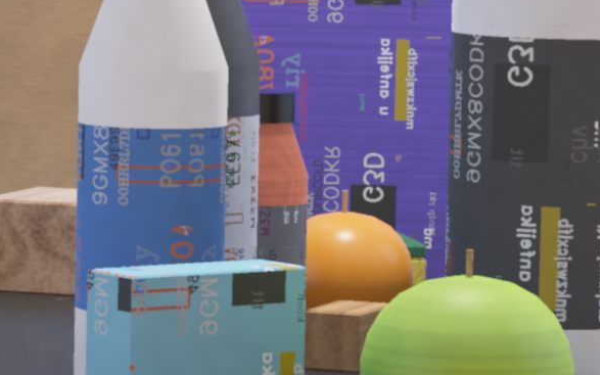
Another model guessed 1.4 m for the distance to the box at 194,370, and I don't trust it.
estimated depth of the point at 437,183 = 2.19 m.
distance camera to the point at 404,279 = 2 m.
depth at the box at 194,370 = 1.6 m.
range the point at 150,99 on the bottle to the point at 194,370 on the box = 0.18 m.
